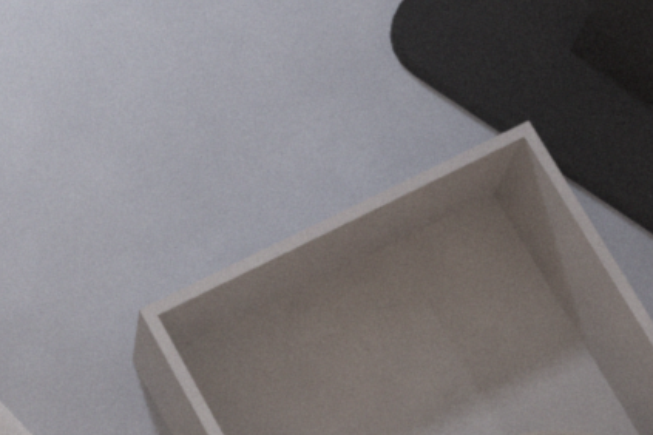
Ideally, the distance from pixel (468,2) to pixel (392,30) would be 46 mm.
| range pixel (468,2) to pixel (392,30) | 42 mm |
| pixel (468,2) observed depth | 1085 mm |
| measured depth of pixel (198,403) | 927 mm |
